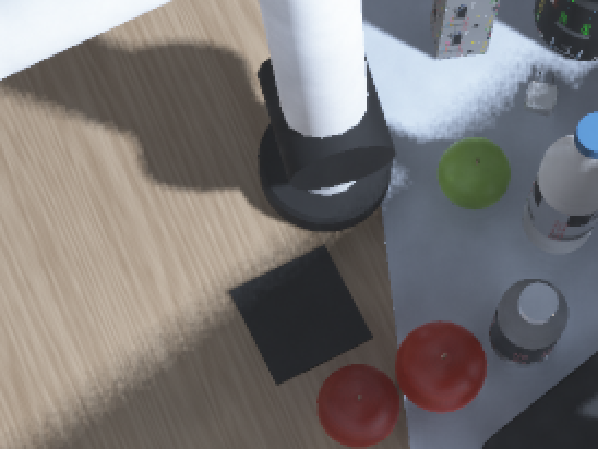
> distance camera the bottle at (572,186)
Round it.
1.4 metres
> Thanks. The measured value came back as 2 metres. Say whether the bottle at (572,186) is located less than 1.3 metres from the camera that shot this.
no
